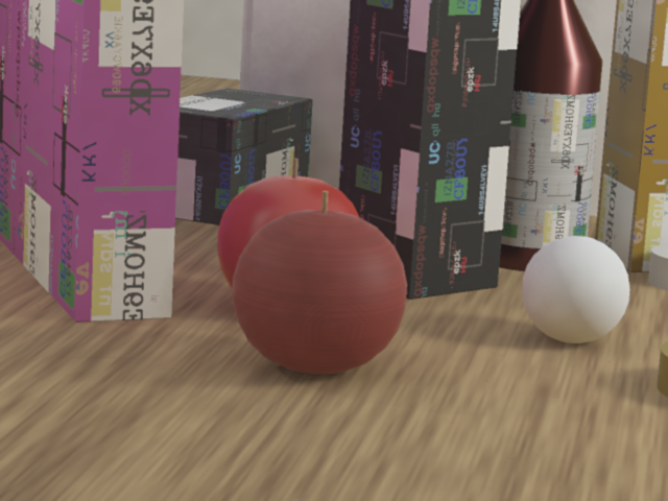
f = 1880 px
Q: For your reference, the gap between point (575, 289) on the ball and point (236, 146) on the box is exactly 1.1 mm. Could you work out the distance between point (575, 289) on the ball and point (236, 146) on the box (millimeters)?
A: That 1.1 mm doesn't fit this picture. I'd estimate 321 mm.
